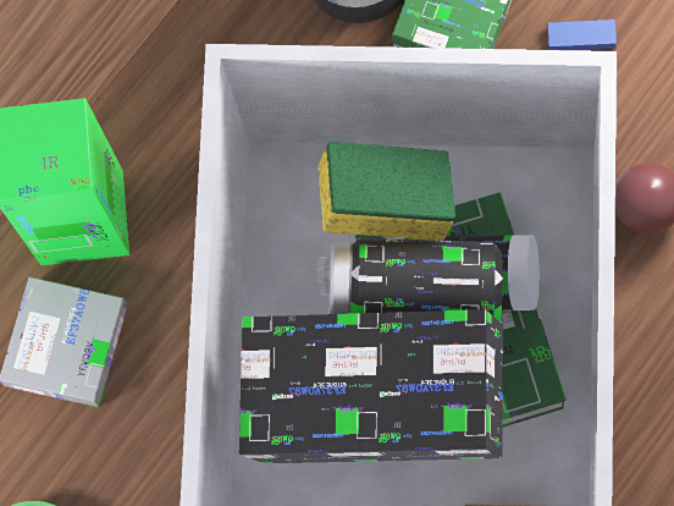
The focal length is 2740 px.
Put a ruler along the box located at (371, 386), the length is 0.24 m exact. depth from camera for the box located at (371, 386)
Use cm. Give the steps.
True size = 24.0 cm (as stated)
Edge pixels: (240, 389), (502, 383)
Apparent size = sqrt((502 - 240)**2 + (389 - 383)**2) = 262 px
Depth = focal length * true size / apparent size = 2740 * 24.0 / 262 = 251.0 cm
